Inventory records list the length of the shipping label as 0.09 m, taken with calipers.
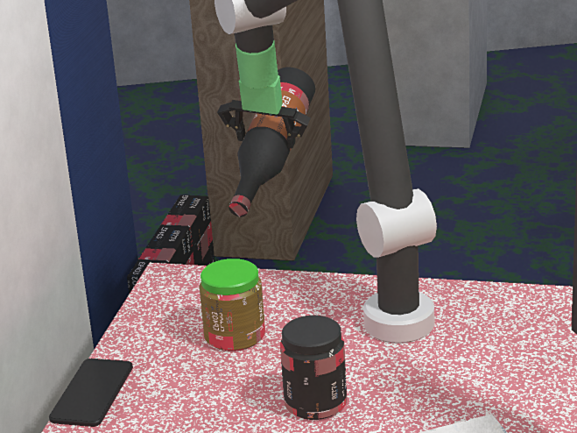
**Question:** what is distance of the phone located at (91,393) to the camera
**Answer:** Looks like 1.87 m.

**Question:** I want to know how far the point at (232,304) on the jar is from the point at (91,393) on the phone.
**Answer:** Somewhere around 0.22 m.

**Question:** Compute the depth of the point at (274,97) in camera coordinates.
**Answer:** Estimated at 2.18 m.

